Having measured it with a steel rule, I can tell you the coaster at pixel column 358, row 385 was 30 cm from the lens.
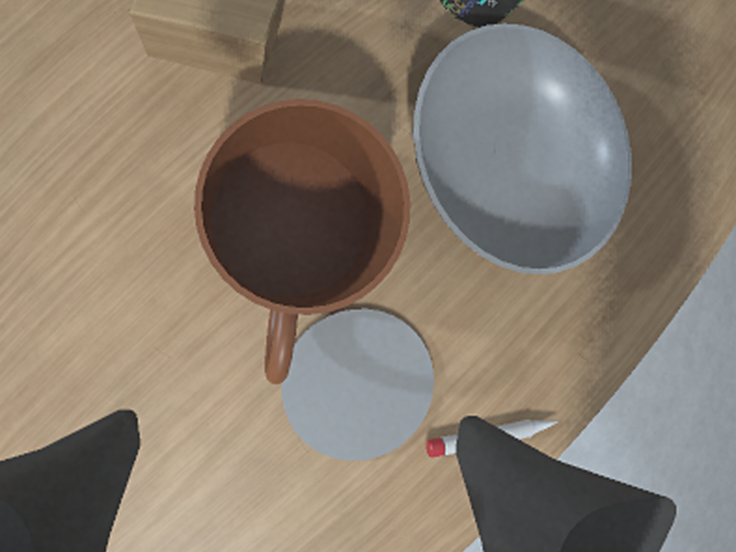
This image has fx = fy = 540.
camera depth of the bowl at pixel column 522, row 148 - 32.2 cm
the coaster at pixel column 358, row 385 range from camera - 30 cm
